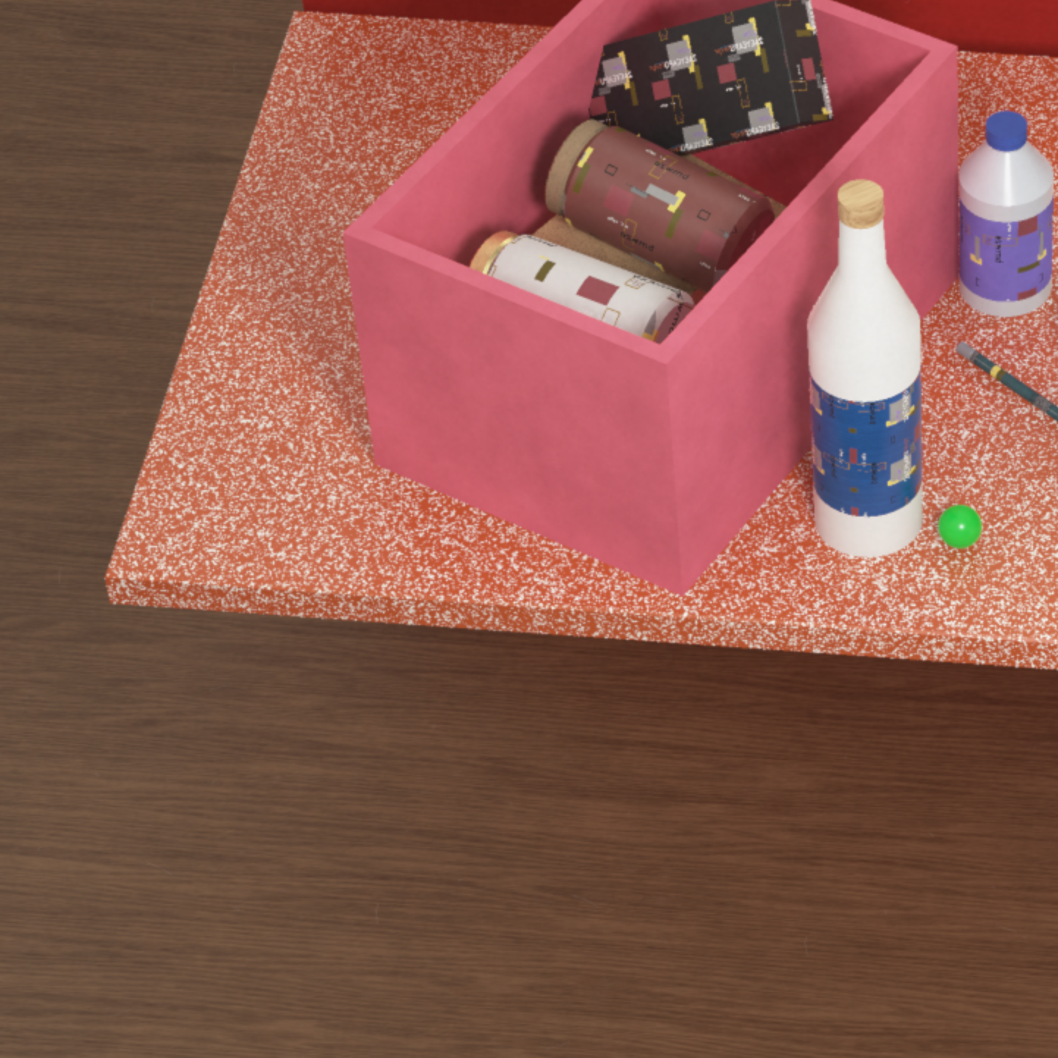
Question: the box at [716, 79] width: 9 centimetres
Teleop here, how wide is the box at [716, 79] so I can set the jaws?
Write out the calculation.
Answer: Physical size ≈ 9.0 cm (as stated)
So the width is 9.0 cm.
